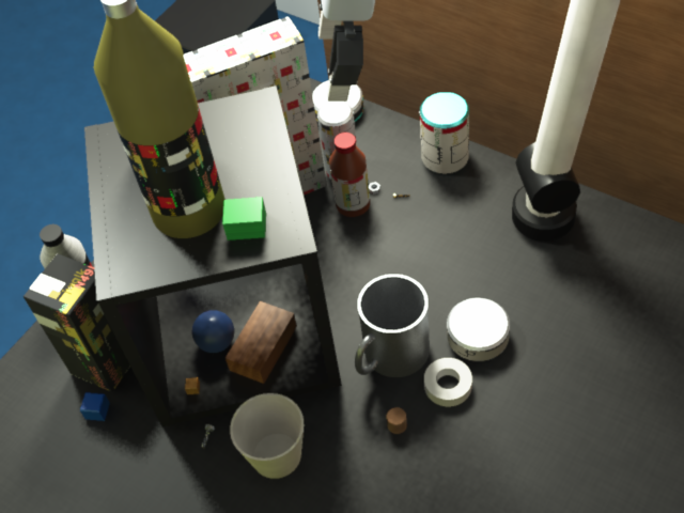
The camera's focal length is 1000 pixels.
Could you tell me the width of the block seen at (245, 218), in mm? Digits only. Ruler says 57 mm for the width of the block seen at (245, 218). 57
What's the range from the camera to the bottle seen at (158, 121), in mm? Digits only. 1182
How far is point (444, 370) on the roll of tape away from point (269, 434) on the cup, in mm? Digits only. 294
